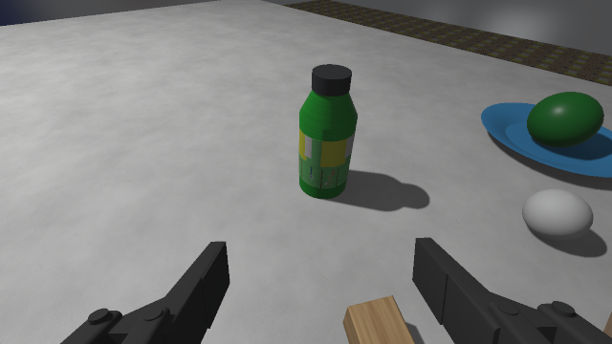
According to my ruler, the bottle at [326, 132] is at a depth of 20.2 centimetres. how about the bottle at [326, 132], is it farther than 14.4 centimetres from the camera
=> Yes.
